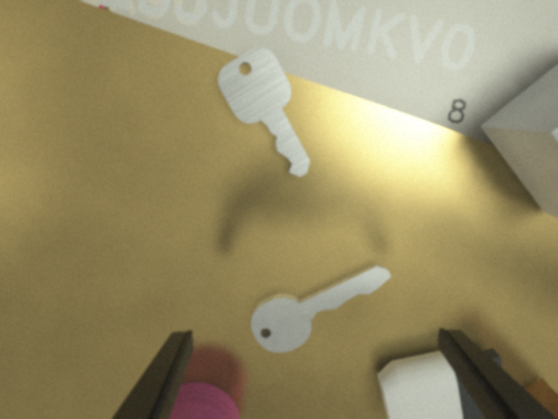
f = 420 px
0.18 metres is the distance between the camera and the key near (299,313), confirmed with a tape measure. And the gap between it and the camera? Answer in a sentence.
The distance between the lens and the key near (299,313) is 0.18 metres.
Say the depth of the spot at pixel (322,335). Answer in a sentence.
Along the camera's viewing axis, the spot at pixel (322,335) is 0.187 metres out.
